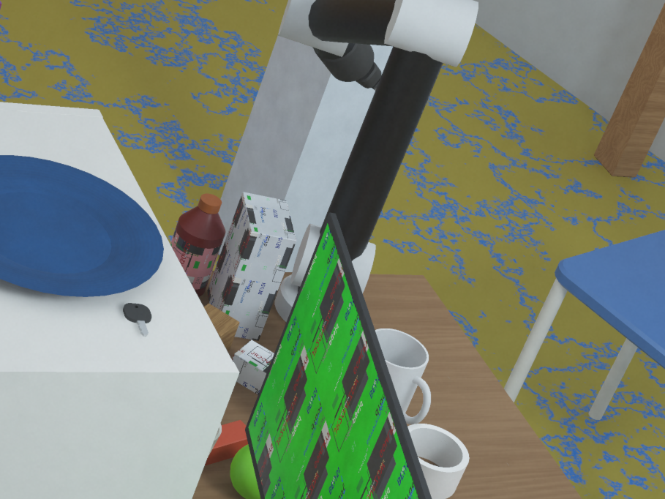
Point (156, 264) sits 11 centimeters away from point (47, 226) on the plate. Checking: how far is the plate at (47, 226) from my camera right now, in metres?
1.75 metres
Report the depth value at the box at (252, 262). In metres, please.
2.48 metres
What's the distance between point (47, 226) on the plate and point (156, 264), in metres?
0.11 metres
